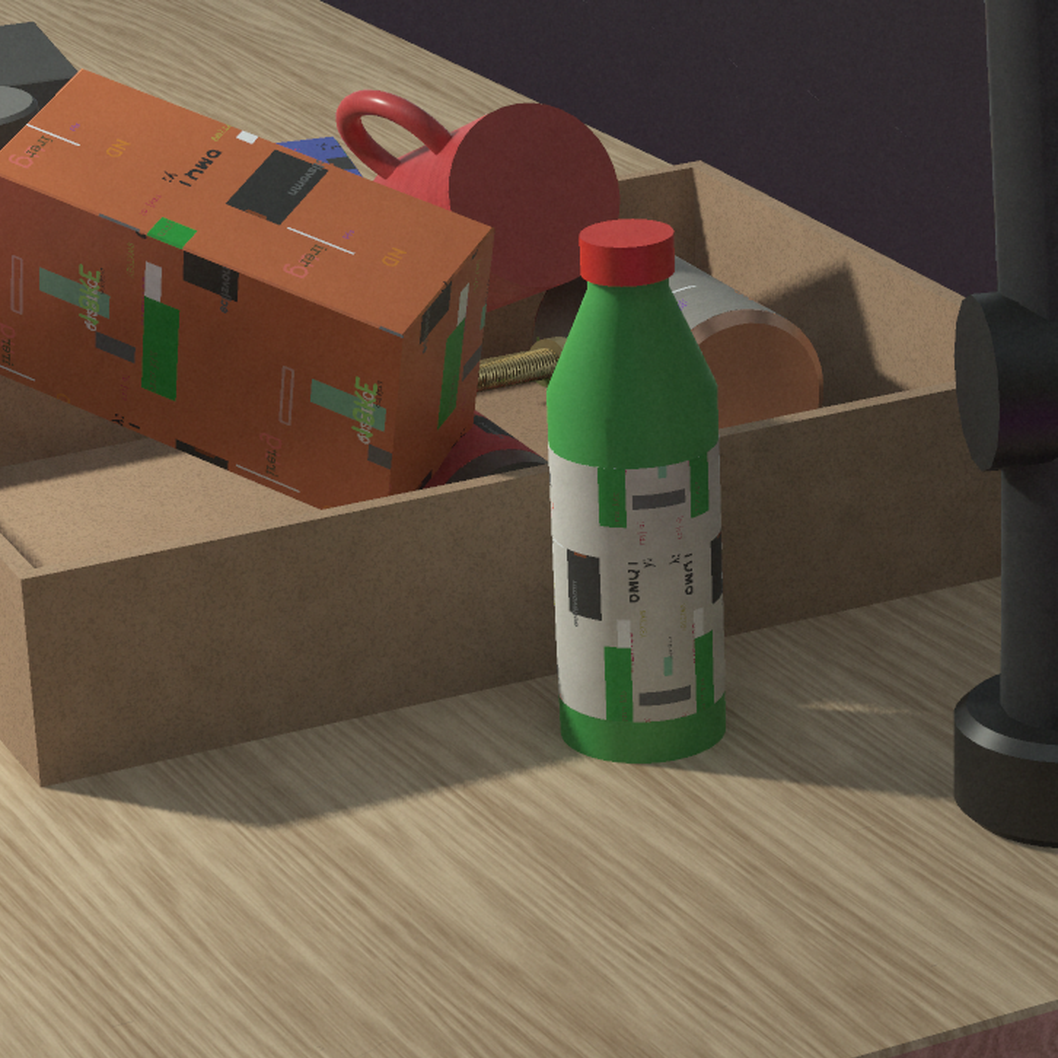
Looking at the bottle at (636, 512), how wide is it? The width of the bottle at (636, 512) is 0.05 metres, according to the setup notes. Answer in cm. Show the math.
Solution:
Actual size ≈ 5.0 cm (given)
So the width is 5.0 cm.
